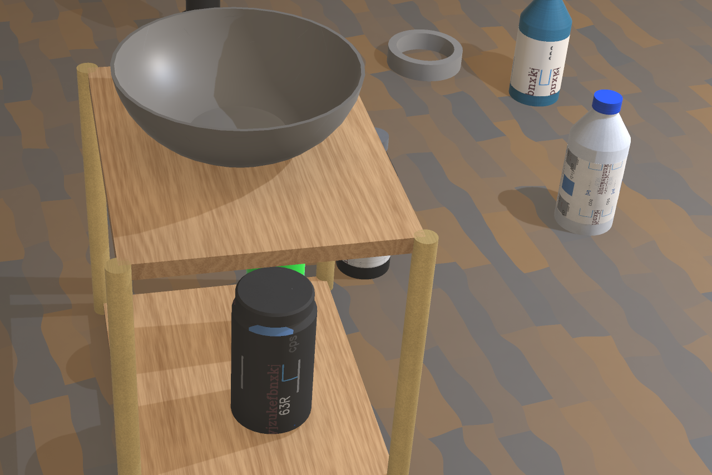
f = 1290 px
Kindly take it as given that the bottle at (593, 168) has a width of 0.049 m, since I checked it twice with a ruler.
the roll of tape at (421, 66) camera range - 1.282 m
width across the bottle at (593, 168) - 0.049 m
